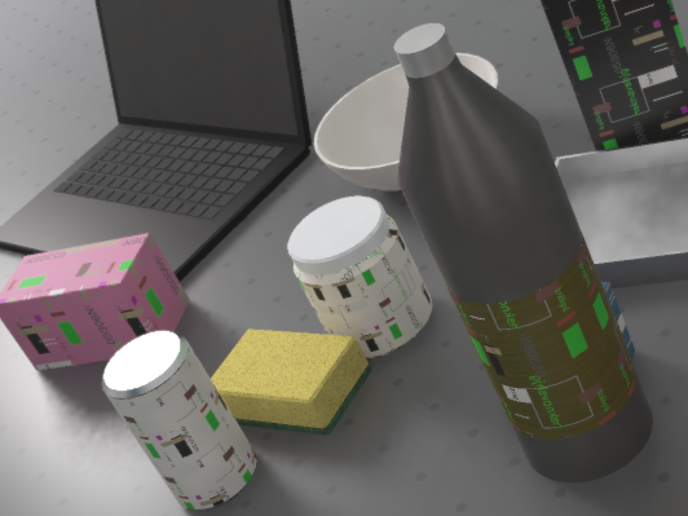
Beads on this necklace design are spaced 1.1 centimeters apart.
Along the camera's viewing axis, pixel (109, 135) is 158.9 centimeters out.
